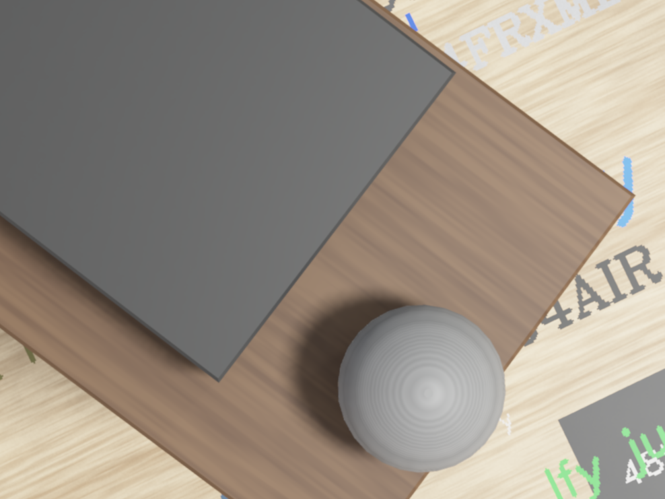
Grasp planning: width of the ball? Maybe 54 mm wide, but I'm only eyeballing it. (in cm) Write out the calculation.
Distance ≈ 46.9 cm
Edge pixels: (339, 374), (503, 402)
Span in pixels = √((503 − 339)² + (402 − 374)²) = 166 px
Focal length ≈ 2000 px
Physical span = distance × span in pixels / focal length = 46.9 × 166 / 2000 = 3.9 cm
